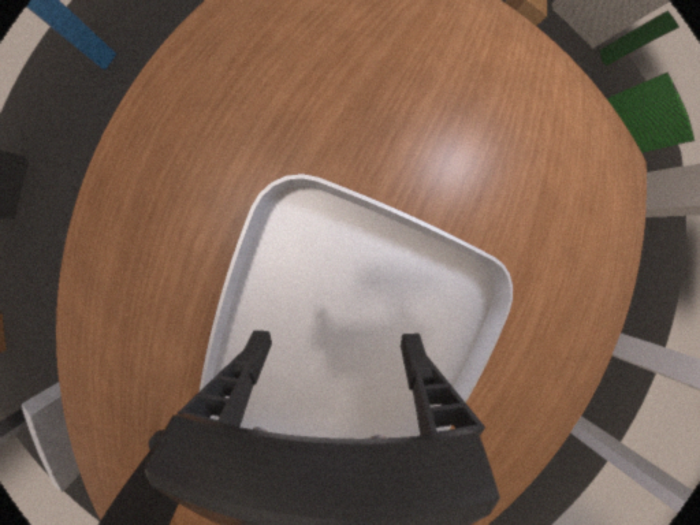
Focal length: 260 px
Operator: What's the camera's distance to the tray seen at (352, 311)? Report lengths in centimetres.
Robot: 25.2
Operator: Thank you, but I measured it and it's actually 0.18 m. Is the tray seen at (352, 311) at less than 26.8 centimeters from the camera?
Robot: Yes.
